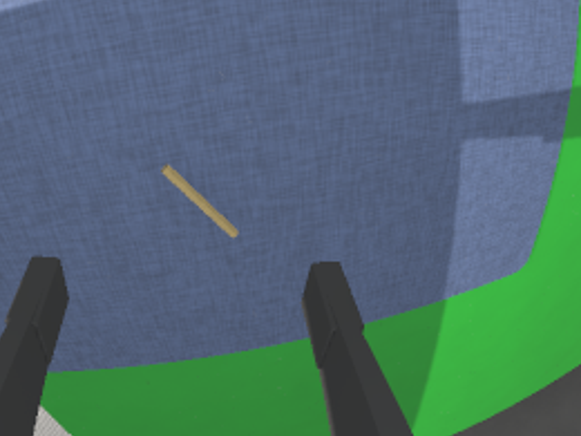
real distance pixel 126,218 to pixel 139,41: 0.093 meters.
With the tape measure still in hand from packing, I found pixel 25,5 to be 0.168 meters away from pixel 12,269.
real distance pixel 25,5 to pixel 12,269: 0.168 meters.
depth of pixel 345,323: 0.127 meters.
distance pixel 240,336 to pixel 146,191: 0.144 meters.
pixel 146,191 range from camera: 0.226 meters.
